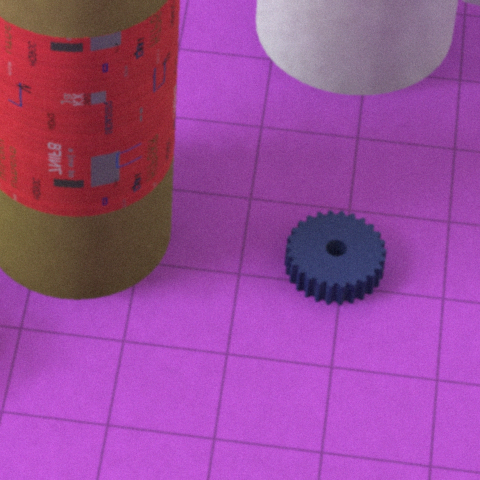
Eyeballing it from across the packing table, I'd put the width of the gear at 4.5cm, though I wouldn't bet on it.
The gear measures 3.1cm across.
